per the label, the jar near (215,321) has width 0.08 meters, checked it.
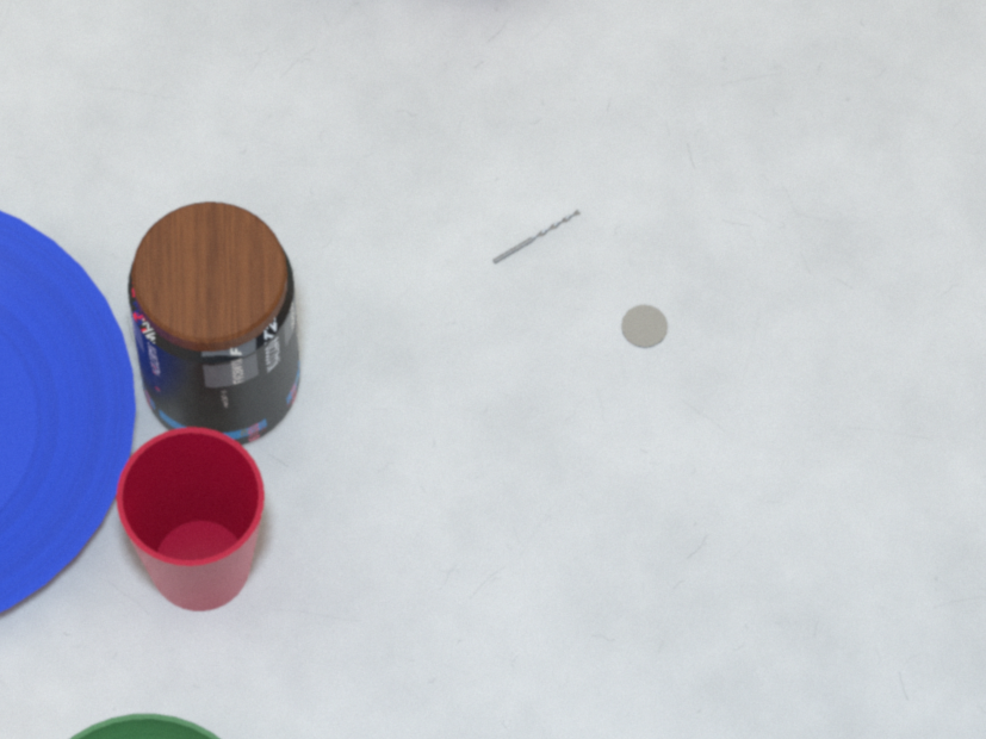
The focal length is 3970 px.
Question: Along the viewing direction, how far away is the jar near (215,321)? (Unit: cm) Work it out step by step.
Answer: True span ≈ 8.0 cm (as stated)
Endpoints: (133, 329), (295, 318)
Apparent span = sqrt((295 - 133)^2 + (329 - 318)^2) = 162 px
Distance = focal length * true span / apparent span = 3970 * 8.0 / 162 = 196.0 cm
